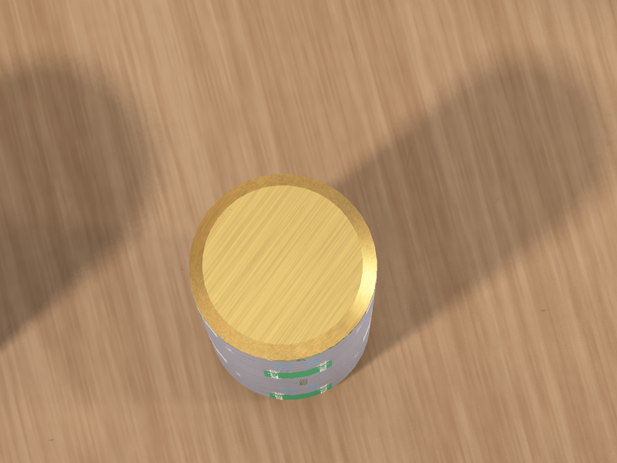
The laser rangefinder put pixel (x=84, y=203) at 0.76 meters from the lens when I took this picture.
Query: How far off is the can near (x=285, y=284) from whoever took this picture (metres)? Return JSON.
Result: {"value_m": 0.637}
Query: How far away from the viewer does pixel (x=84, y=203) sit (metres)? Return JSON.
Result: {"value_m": 0.76}
